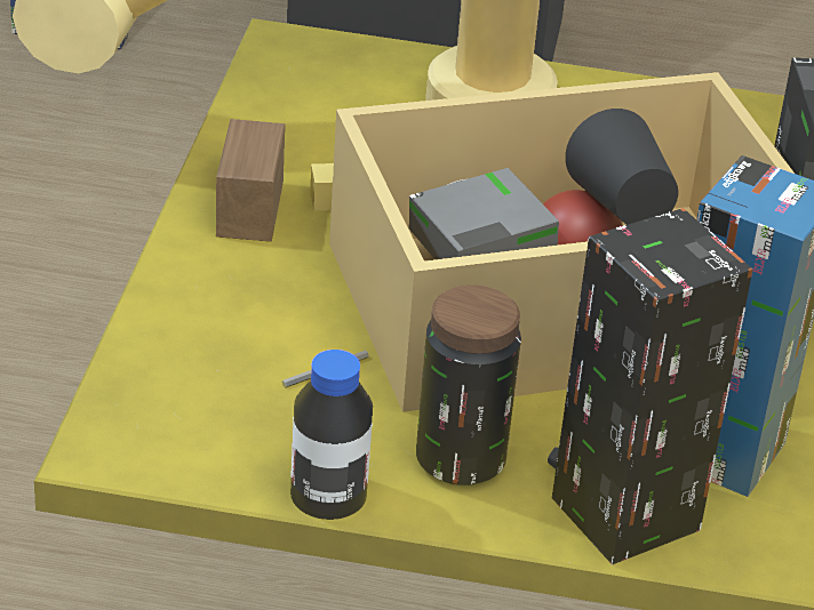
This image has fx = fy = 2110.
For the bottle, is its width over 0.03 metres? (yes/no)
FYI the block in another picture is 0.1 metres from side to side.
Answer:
yes
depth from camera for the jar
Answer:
1.33 metres
